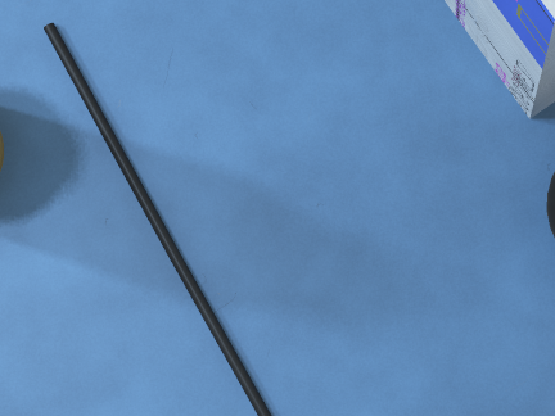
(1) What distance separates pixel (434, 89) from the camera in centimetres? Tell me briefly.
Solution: Measured from the camera, pixel (434, 89) is 66.4 centimetres away.
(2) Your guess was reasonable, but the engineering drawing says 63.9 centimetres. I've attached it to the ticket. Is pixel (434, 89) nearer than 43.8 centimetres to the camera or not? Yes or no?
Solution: No.
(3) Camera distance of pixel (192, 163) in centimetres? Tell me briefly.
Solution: Seen from the camera, pixel (192, 163) lies at a depth of 64.5 centimetres.
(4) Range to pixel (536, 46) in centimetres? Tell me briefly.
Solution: The depth of pixel (536, 46) is 52.7 centimetres.
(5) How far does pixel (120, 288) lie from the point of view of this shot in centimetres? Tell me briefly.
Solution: The distance between the lens and pixel (120, 288) is 64.2 centimetres.
